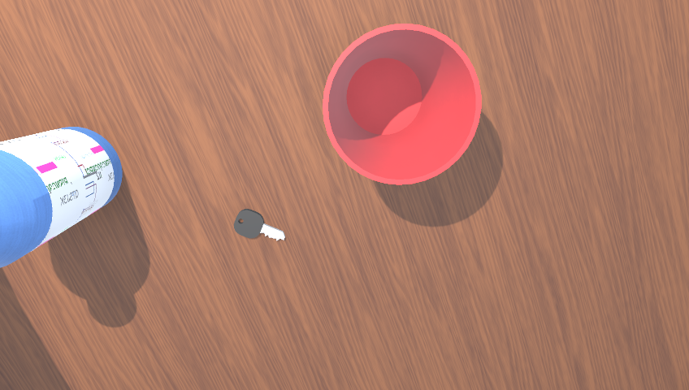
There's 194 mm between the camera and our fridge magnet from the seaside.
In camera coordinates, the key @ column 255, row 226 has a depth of 389 mm.
